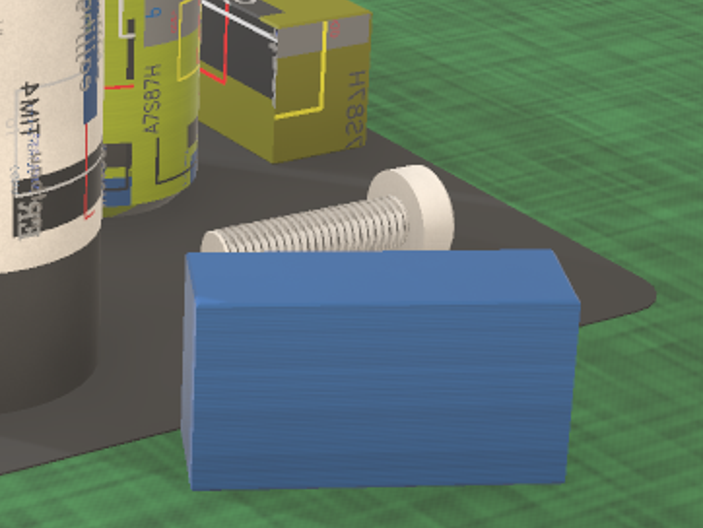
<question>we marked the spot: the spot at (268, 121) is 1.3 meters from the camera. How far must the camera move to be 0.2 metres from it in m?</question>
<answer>1.1</answer>
